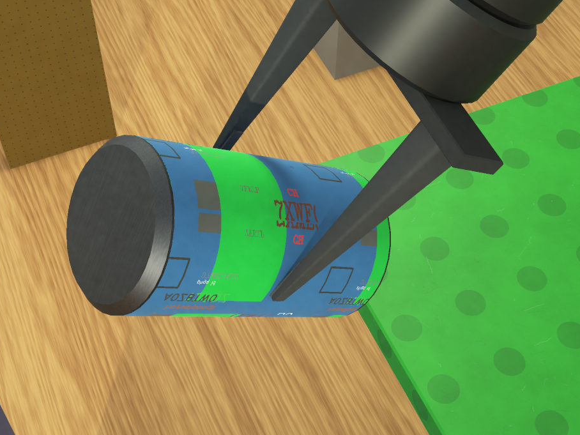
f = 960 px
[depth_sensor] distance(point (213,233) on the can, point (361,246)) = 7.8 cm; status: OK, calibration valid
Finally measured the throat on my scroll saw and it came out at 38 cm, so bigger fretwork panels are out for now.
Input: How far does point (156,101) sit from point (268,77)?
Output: 153.4 cm
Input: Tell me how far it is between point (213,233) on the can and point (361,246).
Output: 7.8 cm
